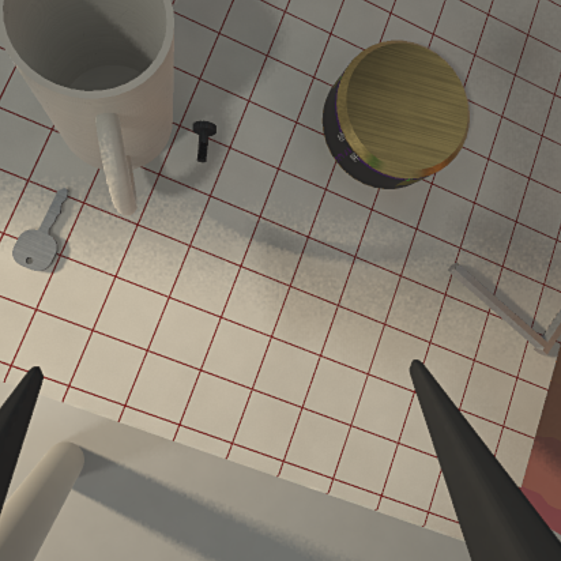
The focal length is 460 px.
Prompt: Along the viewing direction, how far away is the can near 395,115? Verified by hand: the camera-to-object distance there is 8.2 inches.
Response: 8.2 inches

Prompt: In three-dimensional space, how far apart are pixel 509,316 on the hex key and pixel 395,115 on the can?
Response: 4.6 inches

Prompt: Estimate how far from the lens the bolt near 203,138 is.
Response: 8.1 inches

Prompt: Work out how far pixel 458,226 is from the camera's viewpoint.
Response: 9.6 inches

